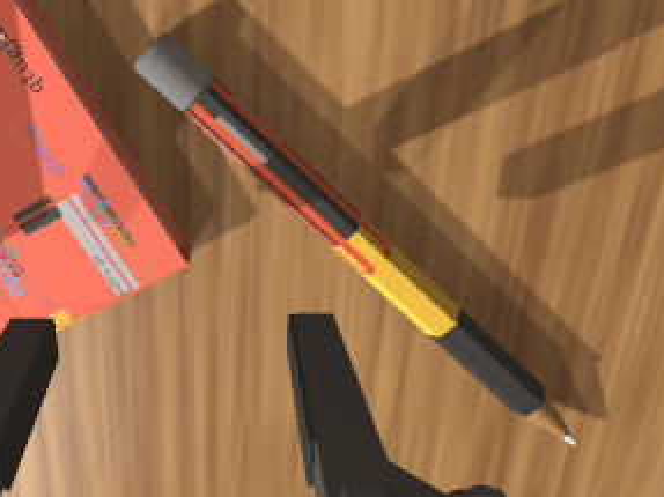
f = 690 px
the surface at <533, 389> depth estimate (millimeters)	179
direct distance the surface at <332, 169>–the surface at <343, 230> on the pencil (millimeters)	14
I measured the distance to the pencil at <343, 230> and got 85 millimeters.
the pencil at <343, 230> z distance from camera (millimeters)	85
